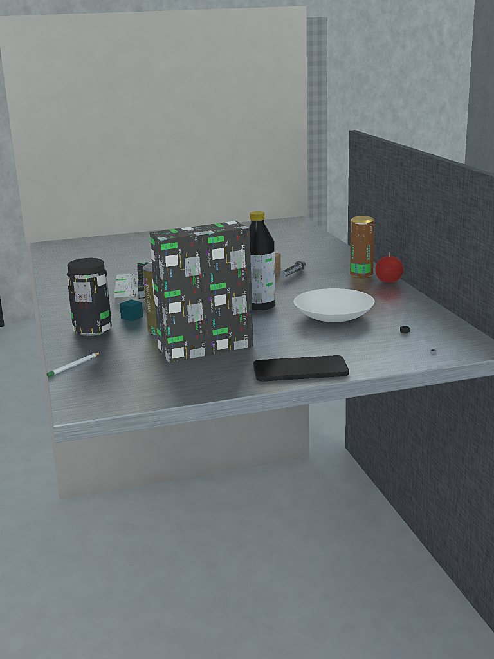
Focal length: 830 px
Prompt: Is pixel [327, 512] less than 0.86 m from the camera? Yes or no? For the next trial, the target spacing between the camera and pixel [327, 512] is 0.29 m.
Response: no

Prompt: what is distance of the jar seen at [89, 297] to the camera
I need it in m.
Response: 1.57

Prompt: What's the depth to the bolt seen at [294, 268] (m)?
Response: 1.92

